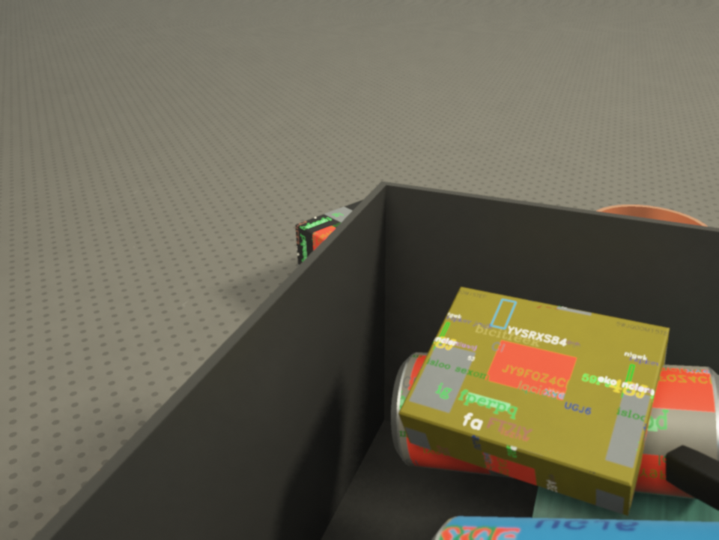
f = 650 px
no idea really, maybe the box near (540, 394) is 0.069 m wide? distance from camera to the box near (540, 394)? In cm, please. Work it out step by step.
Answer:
True size ≈ 9.0 cm
Edge pixels: (421, 367), (649, 422)
Size in the image = √((649 − 421)² + (422 − 367)²) = 235 px
Depth = focal length × true size / size in the image = 650 × 9.0 / 235 = 24.9 cm
